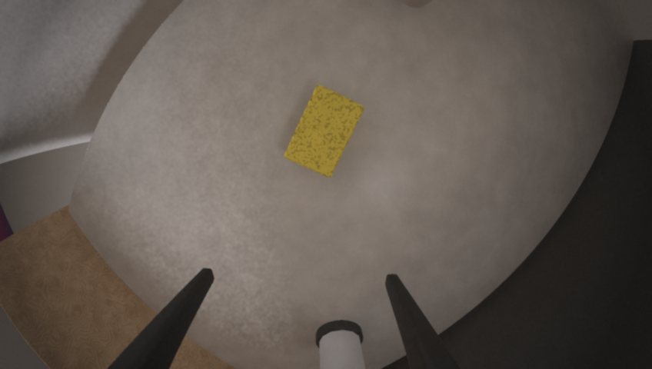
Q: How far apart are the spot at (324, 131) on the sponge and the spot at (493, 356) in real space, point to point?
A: Approximately 51.9 centimetres.
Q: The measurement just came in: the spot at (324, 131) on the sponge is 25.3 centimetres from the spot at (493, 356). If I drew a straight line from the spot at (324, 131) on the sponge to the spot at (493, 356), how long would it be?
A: 25.3 centimetres.
